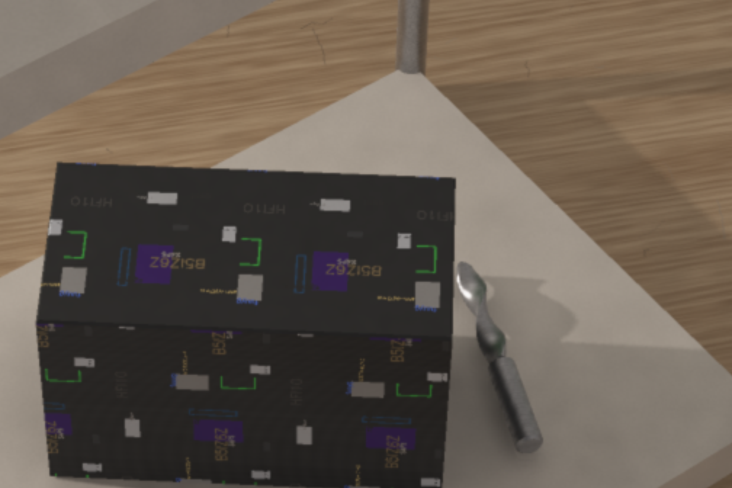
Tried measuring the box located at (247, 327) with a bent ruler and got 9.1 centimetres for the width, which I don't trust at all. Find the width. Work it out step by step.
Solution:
Distance from the camera ≈ 88.7 cm
Endpoints: (36, 317), (451, 335)
Size in pixels = √((451 − 36)² + (335 − 317)²) = 415 px
Focal length ≈ 3080 px
Physical size = distance from the camera × size in pixels ÷ focal length = 88.7 × 415 ÷ 3080 = 12.0 cm
